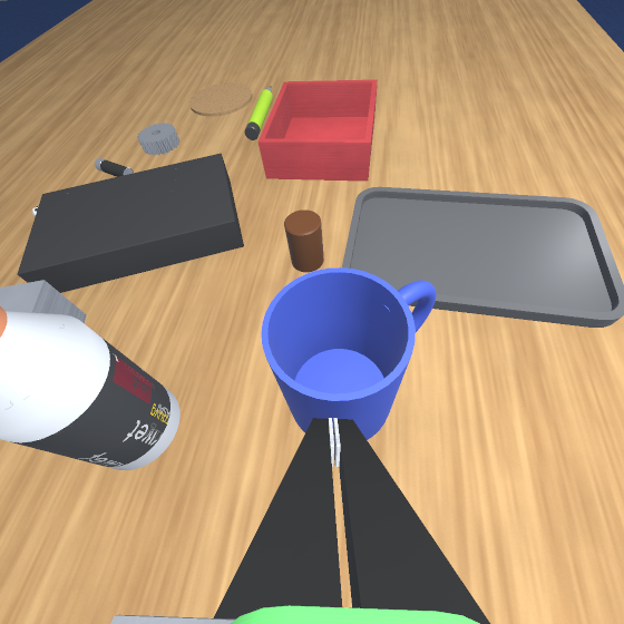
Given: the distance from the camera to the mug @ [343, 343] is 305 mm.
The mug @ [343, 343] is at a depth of 305 mm.
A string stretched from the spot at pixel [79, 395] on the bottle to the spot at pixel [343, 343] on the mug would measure 200 mm.
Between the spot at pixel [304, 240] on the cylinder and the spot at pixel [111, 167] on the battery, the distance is 369 mm.
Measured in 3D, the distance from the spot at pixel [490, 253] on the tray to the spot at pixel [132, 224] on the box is 408 mm.
